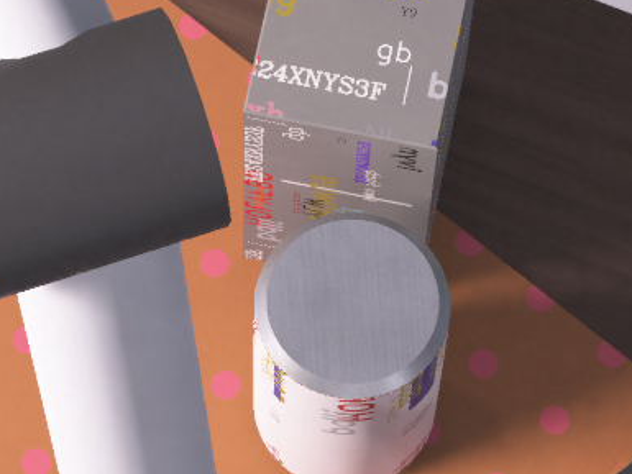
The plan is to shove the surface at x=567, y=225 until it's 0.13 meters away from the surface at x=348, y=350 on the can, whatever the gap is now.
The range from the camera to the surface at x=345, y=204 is 1.39 meters.
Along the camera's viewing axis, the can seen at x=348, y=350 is 1.33 meters out.
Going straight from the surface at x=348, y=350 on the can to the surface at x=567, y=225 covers 0.17 meters.
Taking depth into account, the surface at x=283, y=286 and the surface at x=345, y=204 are 0.06 meters apart.
